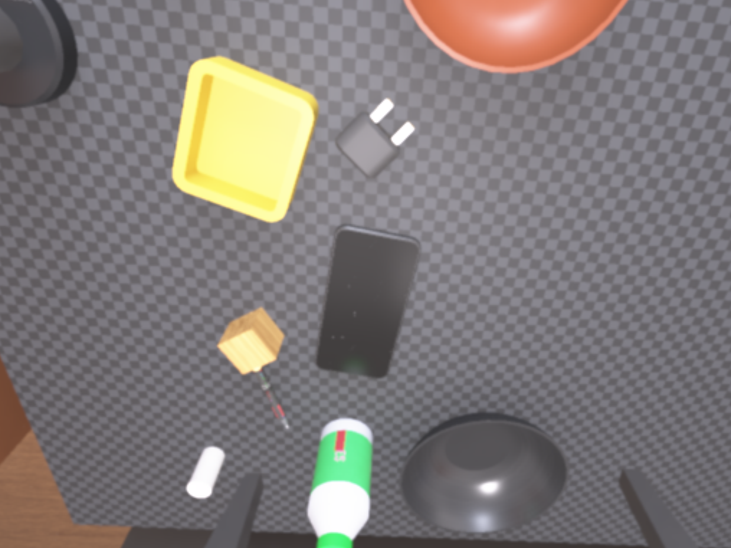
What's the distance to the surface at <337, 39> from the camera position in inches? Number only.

13.3

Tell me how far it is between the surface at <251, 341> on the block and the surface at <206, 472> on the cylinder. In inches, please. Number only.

7.4

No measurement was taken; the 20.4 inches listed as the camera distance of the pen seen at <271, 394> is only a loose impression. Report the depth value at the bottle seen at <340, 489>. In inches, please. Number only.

16.9

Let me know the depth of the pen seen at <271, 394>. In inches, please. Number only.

19

